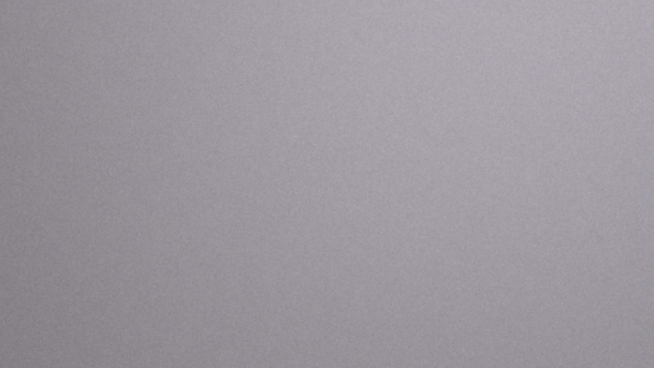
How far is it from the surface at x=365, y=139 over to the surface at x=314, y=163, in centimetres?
It comes to 2.4 cm.
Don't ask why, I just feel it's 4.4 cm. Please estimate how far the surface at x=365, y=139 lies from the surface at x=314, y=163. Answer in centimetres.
About 2.4 cm apart.
